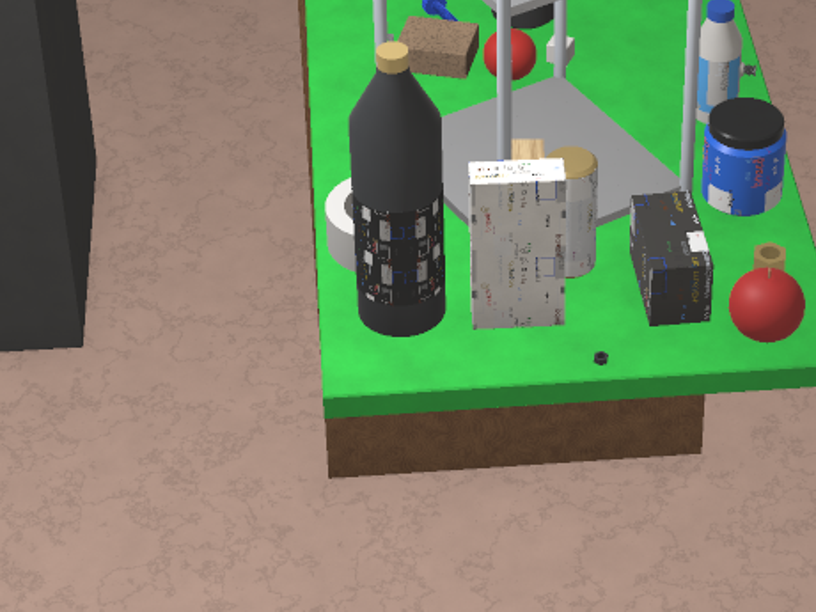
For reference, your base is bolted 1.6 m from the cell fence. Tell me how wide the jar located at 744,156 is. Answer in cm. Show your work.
Depth: about 257.7 cm
Edge pixels: (705, 154), (784, 159)
Span in the image = sqrt((784 - 705)^2 + (159 - 154)^2) = 79 px
Focal length: about 2480 px
Real span = depth * span in the image / focal length = 257.7 * 79 / 2480 = 8.2 cm
